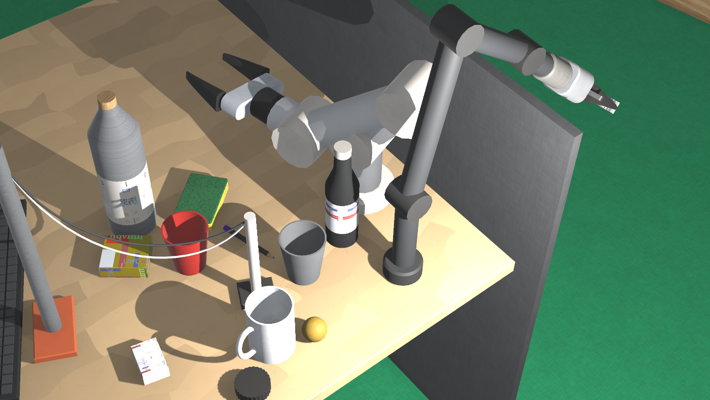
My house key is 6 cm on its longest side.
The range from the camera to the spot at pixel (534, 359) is 274 cm.
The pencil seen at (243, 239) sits 188 cm from the camera.
